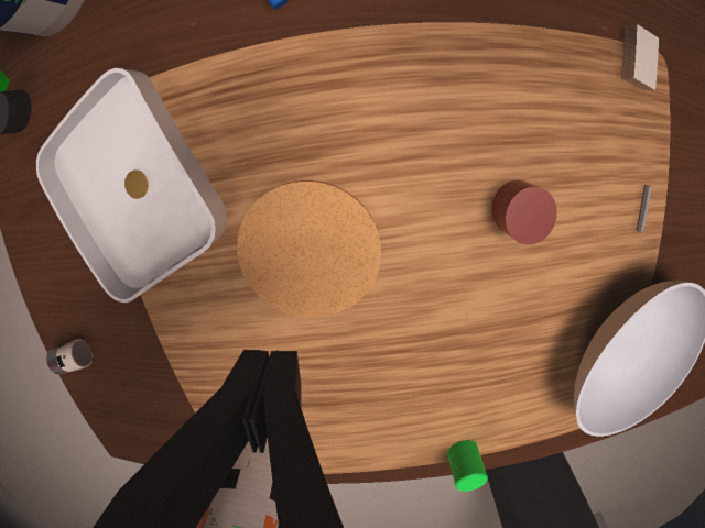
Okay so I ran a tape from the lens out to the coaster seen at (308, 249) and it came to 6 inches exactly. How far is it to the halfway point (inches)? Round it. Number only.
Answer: 3
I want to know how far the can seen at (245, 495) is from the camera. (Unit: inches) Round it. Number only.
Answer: 6
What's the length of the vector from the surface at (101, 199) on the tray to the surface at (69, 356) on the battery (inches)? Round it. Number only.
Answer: 4
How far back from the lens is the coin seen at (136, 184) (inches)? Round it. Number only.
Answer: 5
